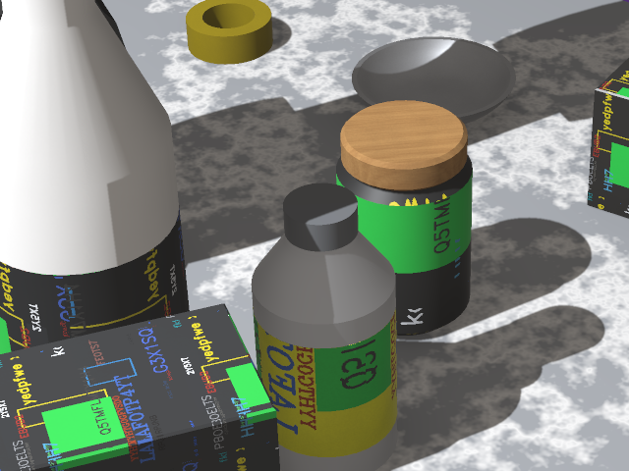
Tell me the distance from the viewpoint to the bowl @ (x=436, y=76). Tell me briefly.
1.015 metres, roughly.

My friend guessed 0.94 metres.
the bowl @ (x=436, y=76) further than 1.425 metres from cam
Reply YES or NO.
NO.

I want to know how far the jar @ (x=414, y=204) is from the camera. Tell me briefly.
Around 0.776 metres.

